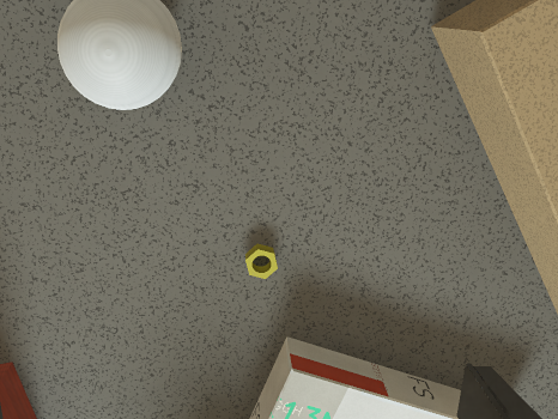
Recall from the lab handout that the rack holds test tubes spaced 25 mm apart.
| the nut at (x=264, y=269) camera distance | 250 mm |
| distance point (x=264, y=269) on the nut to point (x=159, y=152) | 69 mm |
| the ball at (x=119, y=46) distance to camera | 178 mm |
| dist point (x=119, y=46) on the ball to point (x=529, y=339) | 229 mm |
